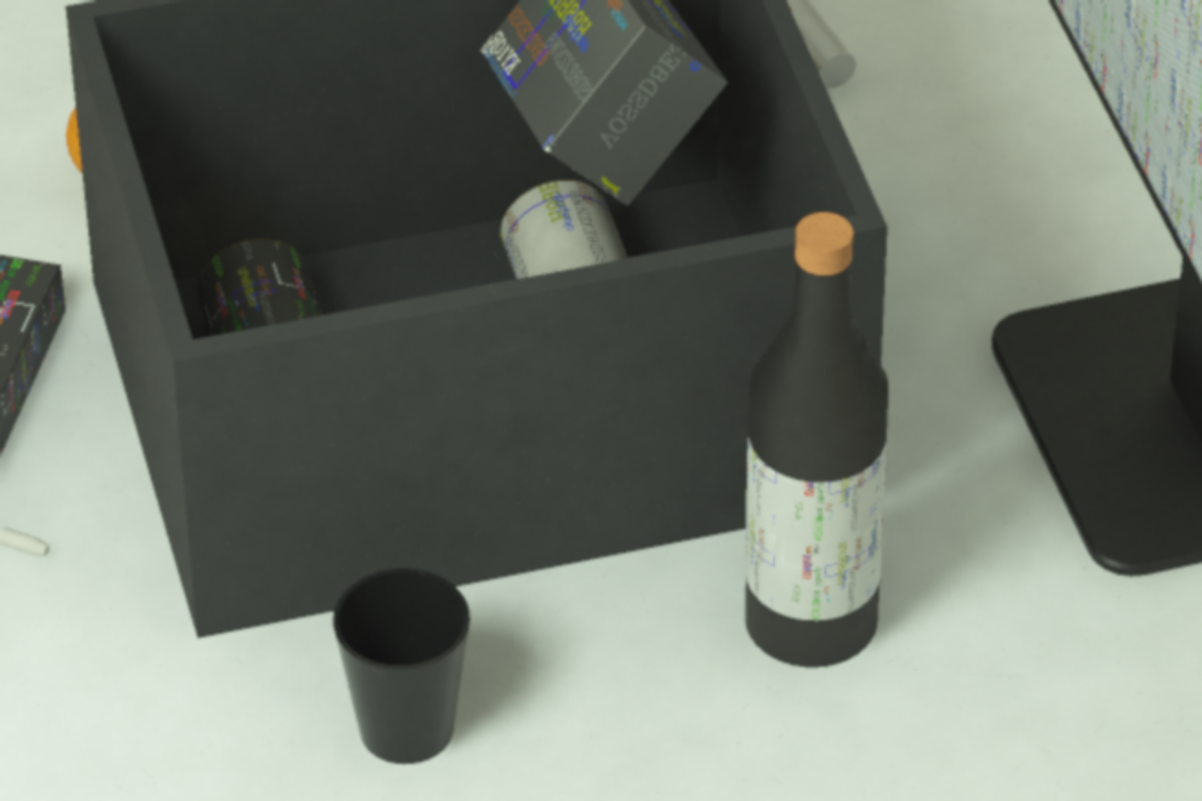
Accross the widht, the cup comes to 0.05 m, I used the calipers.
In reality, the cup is 0.05 m wide.
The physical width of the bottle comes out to 0.06 m.
